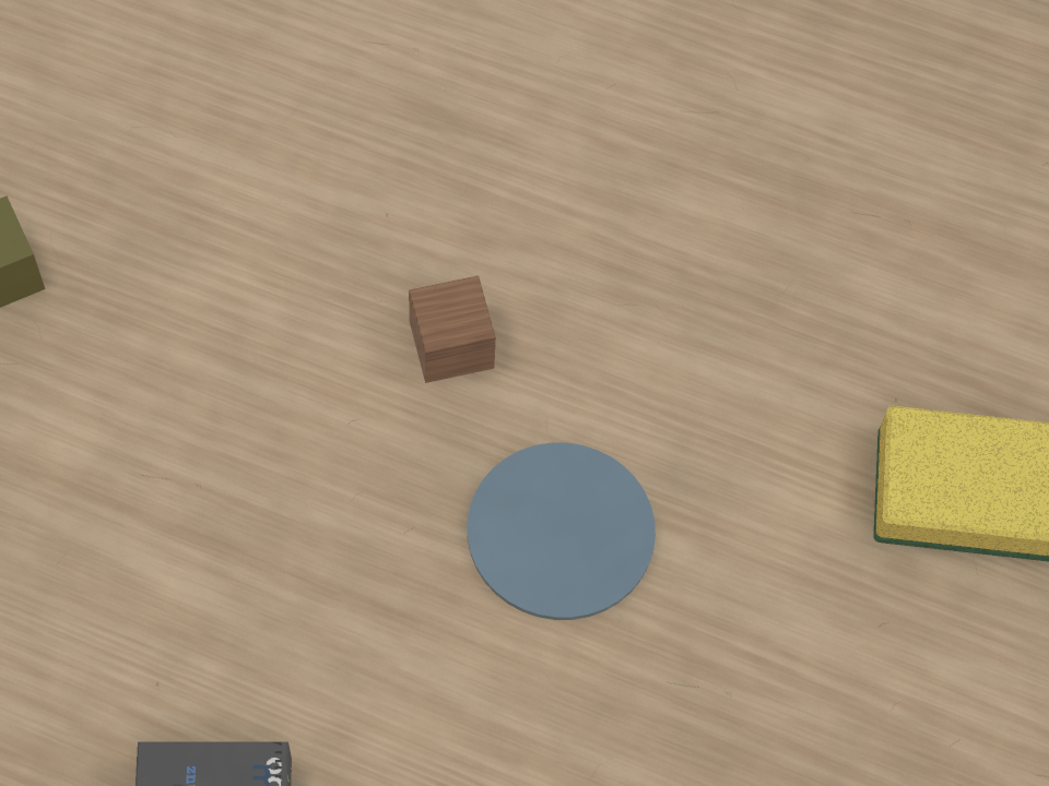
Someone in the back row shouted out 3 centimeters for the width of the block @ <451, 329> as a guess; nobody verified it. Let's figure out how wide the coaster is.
That'd be about 8.7 centimeters.
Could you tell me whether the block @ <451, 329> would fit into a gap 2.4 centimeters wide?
No
